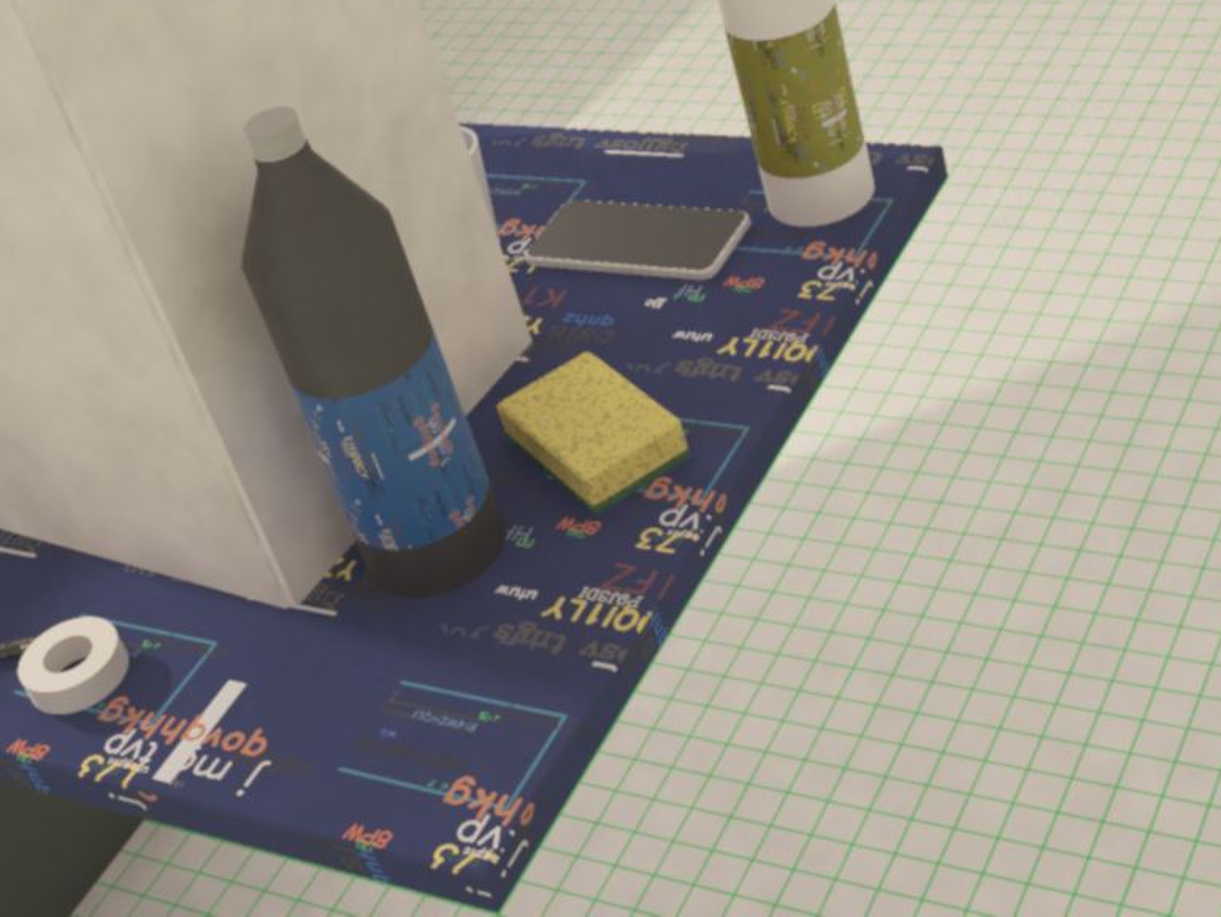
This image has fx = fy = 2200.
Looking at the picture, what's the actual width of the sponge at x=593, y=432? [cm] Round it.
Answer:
8
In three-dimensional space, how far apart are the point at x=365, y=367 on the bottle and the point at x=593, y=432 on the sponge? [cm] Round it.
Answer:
19
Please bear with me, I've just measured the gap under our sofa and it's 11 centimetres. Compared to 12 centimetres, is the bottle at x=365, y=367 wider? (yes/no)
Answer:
no
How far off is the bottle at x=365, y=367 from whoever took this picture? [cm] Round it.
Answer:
122
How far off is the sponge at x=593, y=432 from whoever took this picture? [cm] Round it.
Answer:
135
